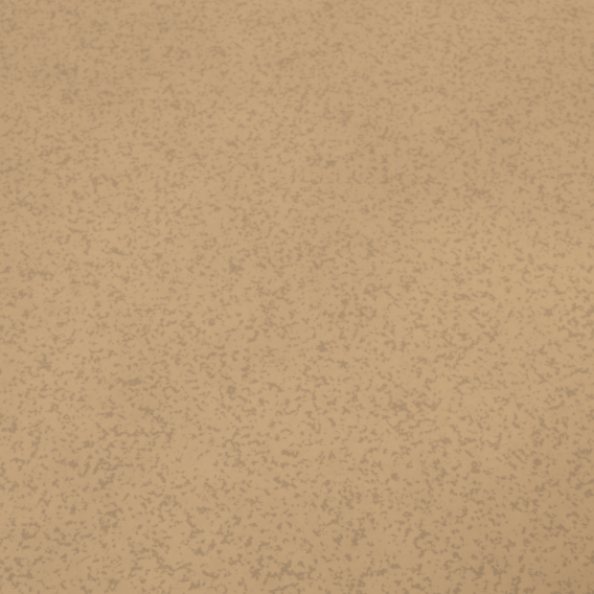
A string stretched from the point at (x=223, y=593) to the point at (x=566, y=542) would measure 1.8 inches.
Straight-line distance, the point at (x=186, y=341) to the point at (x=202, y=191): 1.2 inches.
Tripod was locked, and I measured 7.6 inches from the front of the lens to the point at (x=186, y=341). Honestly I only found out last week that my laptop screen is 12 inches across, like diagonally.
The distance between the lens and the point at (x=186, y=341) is 7.6 inches.
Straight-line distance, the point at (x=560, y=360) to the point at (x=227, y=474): 2.1 inches.
